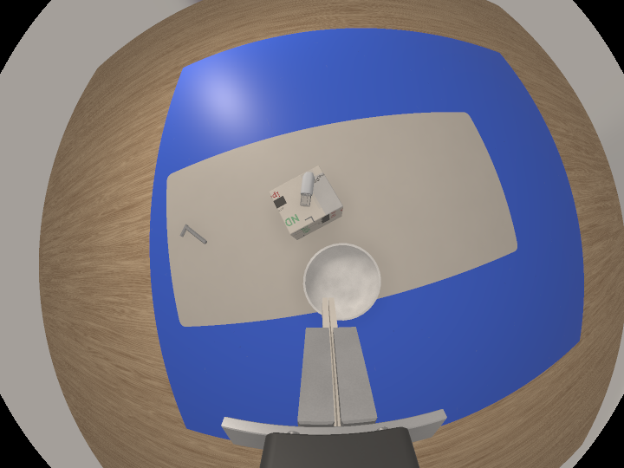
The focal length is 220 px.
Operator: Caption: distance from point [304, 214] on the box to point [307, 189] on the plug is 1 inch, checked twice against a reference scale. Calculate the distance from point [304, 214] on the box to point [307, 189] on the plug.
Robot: 1 inch.
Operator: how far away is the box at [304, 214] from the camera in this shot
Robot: Roughly 8.6 inches.
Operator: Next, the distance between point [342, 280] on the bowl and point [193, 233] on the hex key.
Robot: Roughly 8.2 inches.
